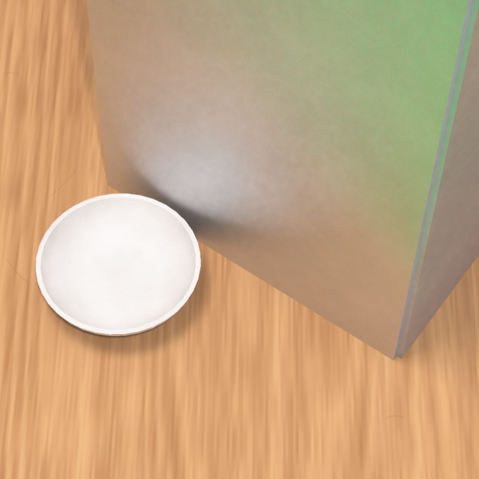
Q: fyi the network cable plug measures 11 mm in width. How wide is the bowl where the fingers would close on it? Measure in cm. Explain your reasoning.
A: Distance from the camera: about 94.2 cm
Edges: (36, 264), (199, 264)
Size in the image = 199 - 36 = 163 px
Focal length: about 1490 px
Actual size = distance from the camera * size in the image / focal length = 94.2 * 163 / 1490 = 10.3 cm
